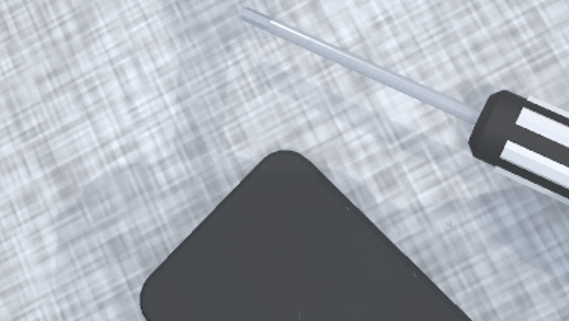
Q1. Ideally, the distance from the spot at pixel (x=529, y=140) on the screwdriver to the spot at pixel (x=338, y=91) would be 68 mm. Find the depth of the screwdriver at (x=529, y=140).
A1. around 231 mm

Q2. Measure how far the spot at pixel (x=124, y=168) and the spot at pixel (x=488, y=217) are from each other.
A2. around 116 mm

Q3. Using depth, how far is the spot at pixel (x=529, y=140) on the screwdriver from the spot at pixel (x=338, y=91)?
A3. around 63 mm

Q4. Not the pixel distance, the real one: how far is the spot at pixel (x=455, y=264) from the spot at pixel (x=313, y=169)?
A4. around 51 mm

